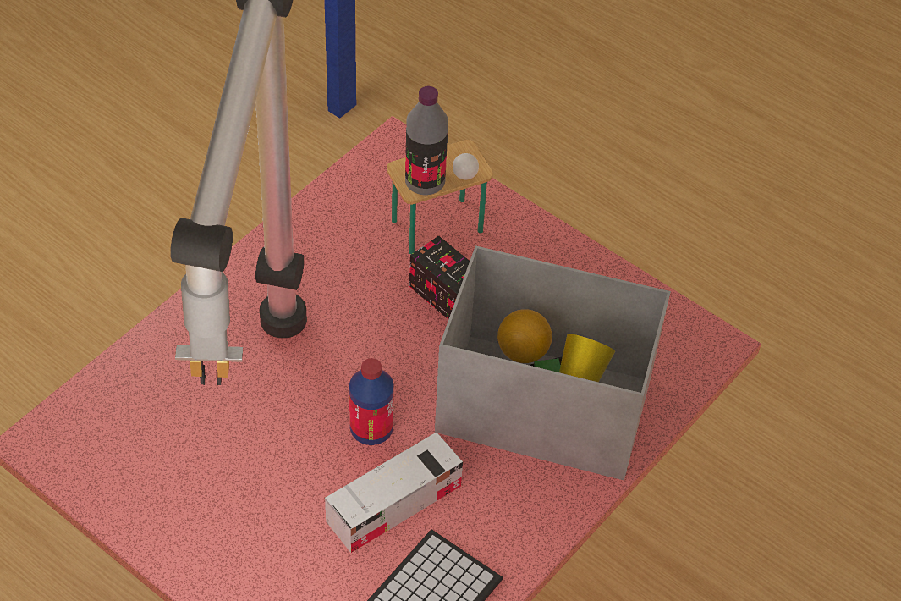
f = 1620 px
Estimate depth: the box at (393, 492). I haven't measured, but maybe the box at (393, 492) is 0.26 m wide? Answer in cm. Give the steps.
True span ~ 8.8 cm
Endpoints: (379, 466), (409, 516)
Apparent span = sqrt((409 - 379)**2 + (516 - 466)**2) = 58 px
Distance from the camera = focal length * true span / apparent span = 1620 * 8.8 / 58 = 245.8 cm
